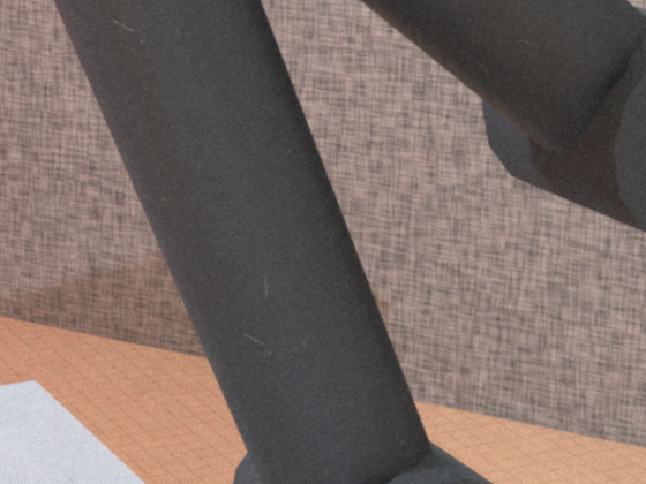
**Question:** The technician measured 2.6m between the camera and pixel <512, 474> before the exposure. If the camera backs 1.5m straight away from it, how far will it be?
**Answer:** 4.1m

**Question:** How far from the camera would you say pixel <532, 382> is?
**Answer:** 2.75m

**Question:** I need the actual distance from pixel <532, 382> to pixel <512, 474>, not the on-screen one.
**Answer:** 0.19m

